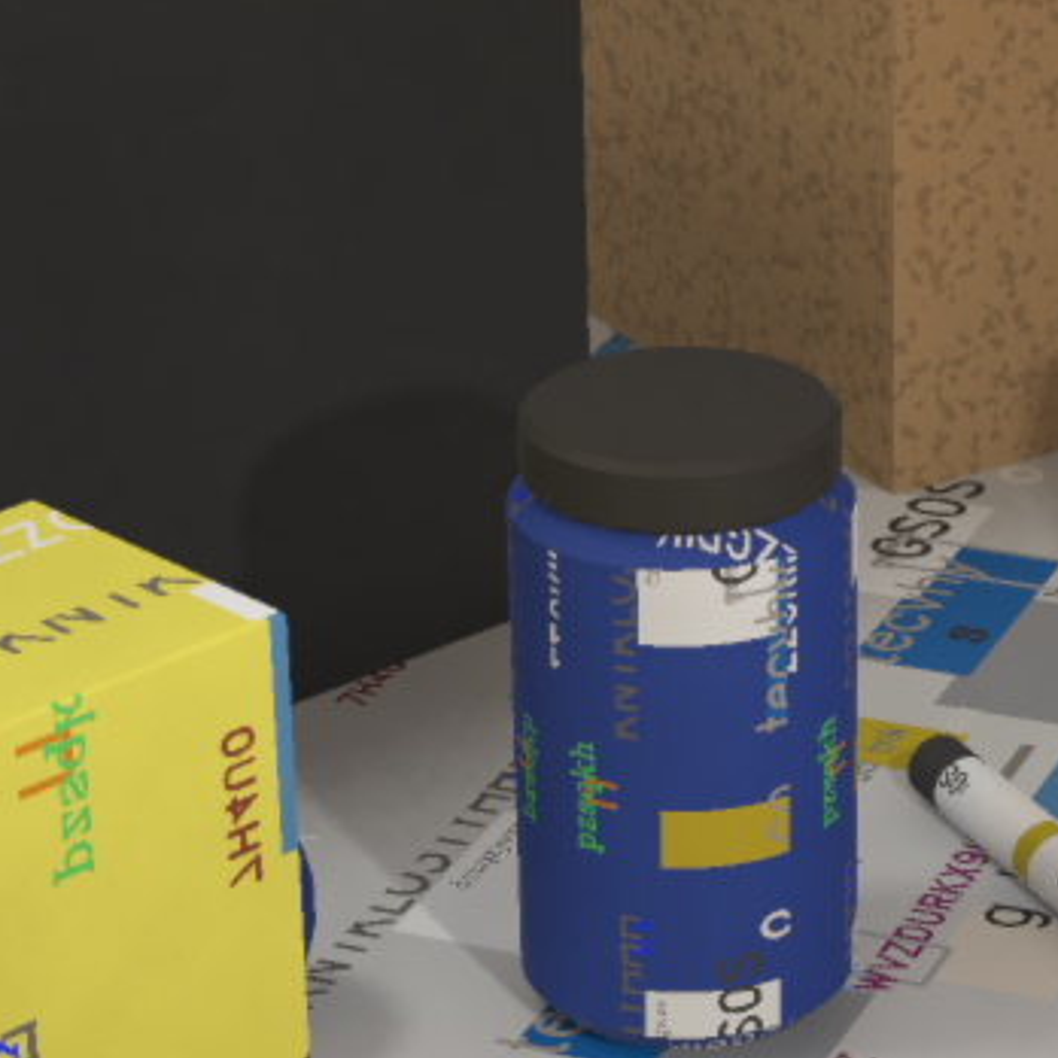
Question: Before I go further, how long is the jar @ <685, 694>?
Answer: about 138 millimetres

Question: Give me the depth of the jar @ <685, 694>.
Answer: about 976 millimetres

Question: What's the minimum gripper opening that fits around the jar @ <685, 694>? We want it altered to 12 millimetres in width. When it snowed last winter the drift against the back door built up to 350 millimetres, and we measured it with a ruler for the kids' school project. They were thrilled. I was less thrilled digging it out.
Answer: about 67 millimetres

